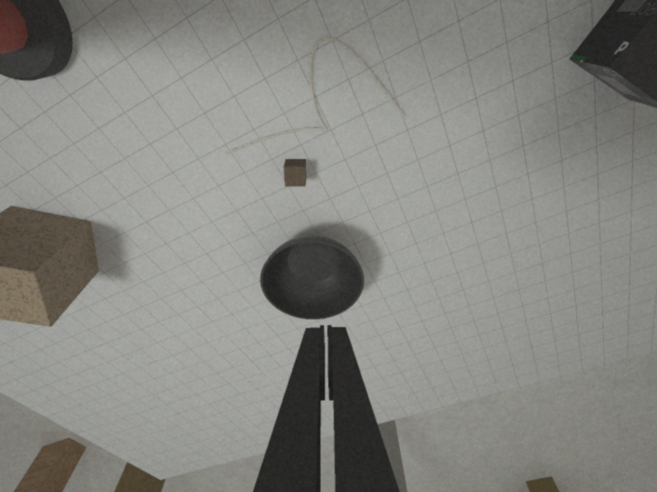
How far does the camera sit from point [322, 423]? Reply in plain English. I'd estimate 68cm.
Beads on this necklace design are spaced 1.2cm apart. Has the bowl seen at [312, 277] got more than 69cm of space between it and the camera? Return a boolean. False
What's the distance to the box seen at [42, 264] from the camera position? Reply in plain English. Around 34cm.
